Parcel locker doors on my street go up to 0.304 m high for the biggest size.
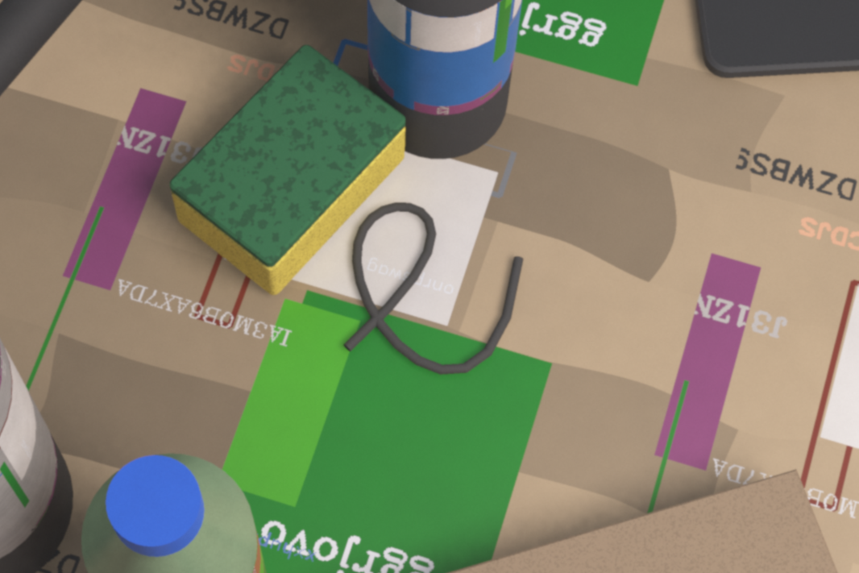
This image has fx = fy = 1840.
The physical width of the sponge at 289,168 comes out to 0.063 m.
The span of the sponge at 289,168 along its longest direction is 0.091 m.
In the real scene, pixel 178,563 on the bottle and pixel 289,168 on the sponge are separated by 0.205 m, point to point.
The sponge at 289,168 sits 0.742 m from the camera.
